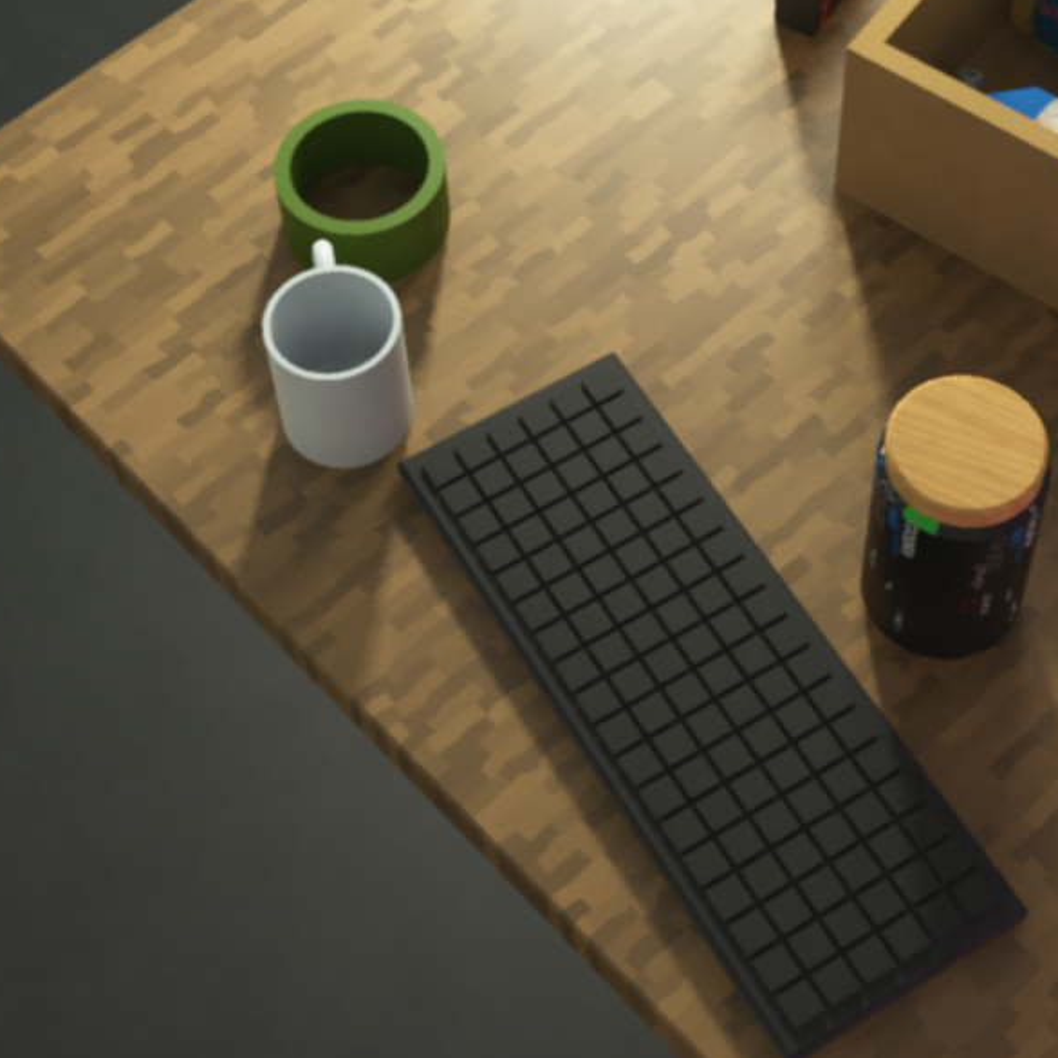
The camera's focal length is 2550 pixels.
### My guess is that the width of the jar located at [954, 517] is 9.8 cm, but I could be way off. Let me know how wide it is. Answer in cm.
7.7

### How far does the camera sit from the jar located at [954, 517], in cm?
113.7

